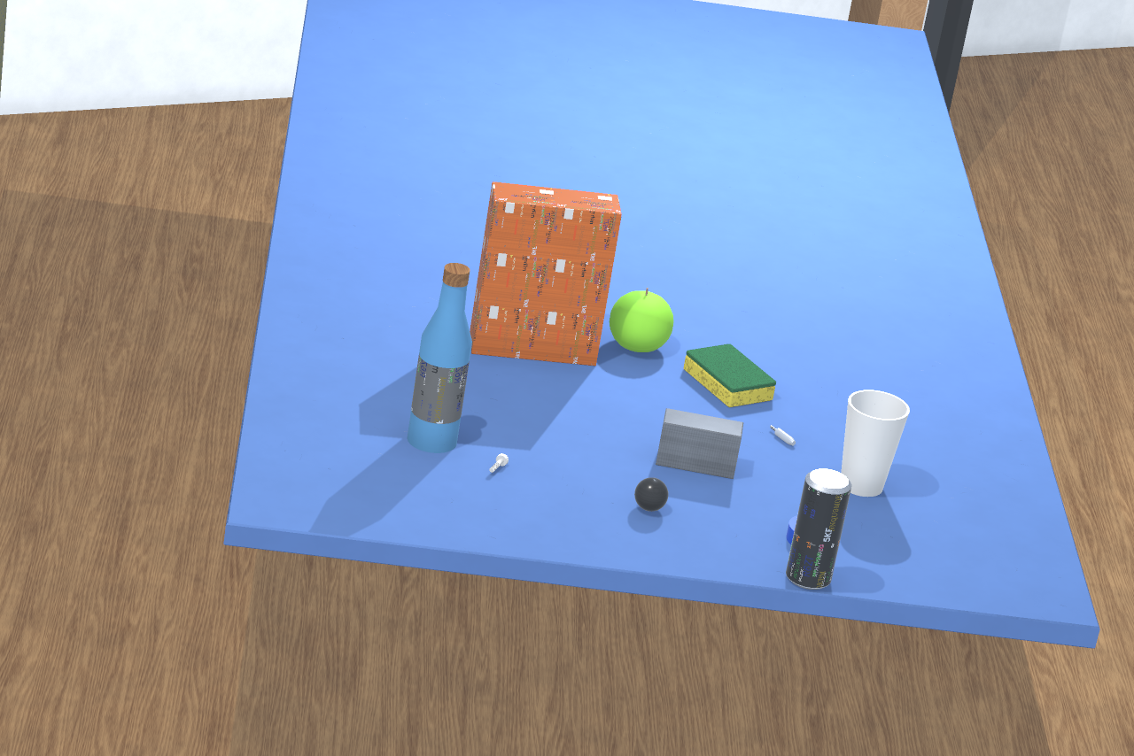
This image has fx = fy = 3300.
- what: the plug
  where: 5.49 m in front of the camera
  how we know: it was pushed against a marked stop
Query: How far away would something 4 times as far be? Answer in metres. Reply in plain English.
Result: That would be 21.96 m.
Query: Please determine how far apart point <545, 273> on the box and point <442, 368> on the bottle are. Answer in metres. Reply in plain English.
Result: It comes to 0.4 m.
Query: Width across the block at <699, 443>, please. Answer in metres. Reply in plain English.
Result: 0.13 m wide.
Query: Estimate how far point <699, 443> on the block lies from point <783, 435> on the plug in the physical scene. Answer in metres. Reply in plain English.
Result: I get 0.22 m.
